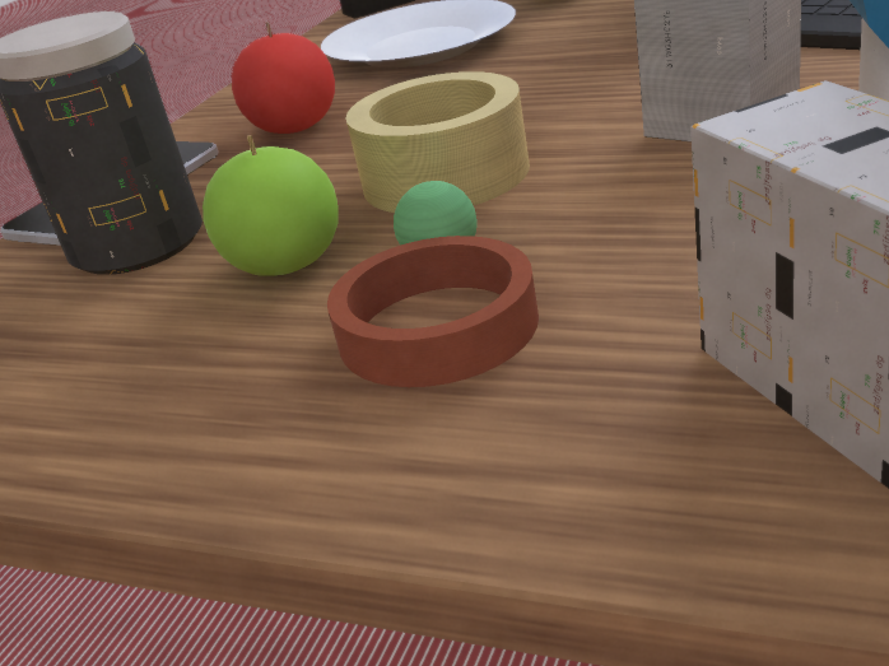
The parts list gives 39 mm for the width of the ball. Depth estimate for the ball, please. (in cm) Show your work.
Actual size ≈ 3.9 cm (from the question)
Edges: (393, 215), (472, 206)
Apparent size = √((472 - 393)² + (215 - 206)²) = 80 px
Focal length ≈ 1010 px
Distance from the camera = focal length × actual size / apparent size = 1010 × 3.9 / 80 = 49.2 cm
